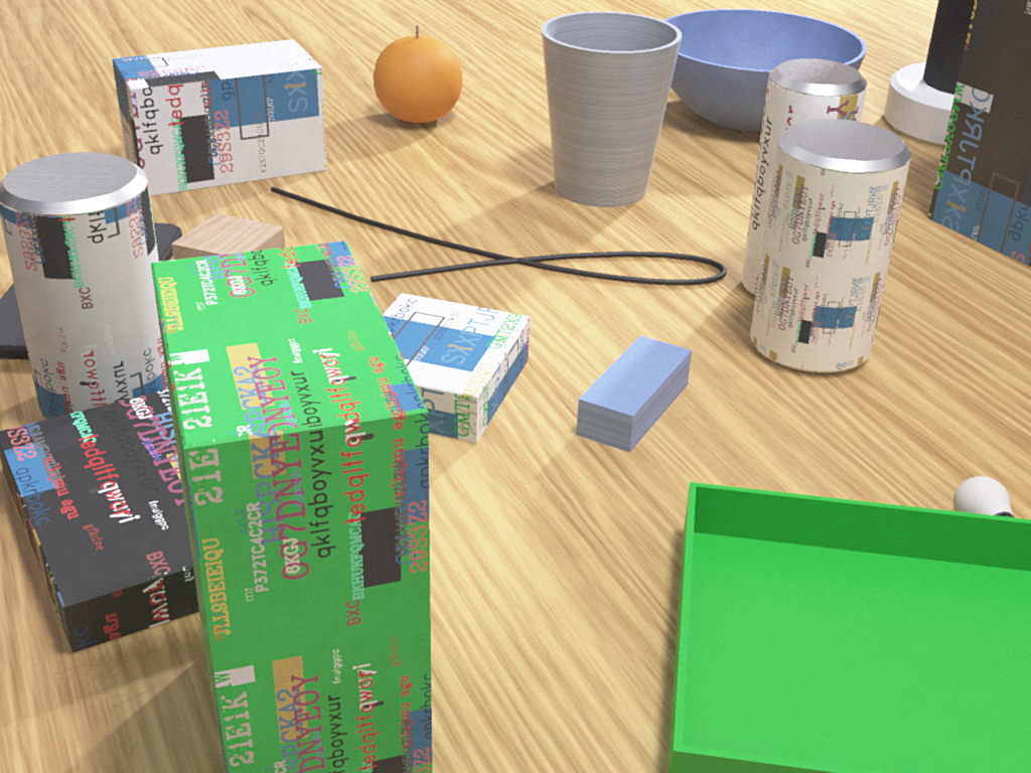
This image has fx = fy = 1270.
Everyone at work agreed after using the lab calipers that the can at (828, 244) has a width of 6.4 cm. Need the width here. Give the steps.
Real size = 6.4 cm (given)
So the width is 6.4 cm.
